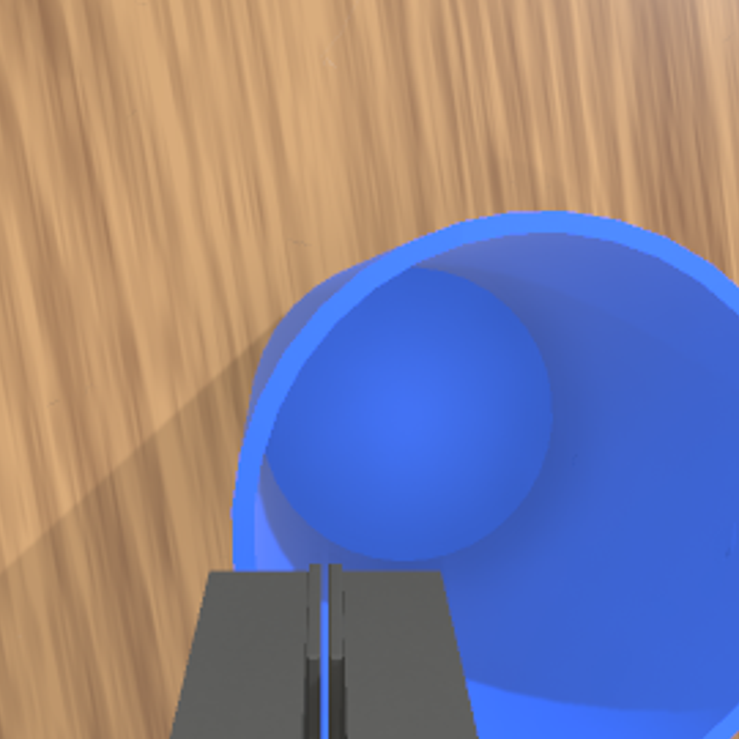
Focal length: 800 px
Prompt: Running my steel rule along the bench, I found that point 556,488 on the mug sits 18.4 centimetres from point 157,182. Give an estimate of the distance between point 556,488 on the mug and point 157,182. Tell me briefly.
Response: From what you told me, 18.4 centimetres.

